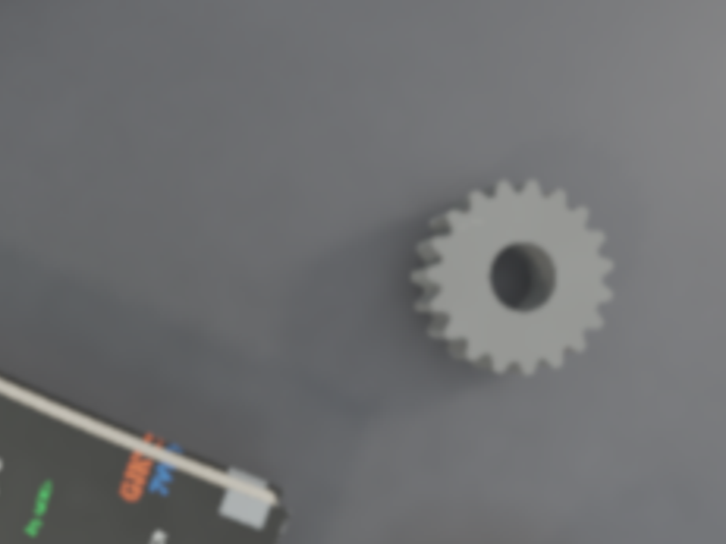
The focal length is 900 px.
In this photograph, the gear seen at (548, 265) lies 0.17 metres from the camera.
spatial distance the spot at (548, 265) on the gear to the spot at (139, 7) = 0.1 metres
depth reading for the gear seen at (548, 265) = 0.17 metres
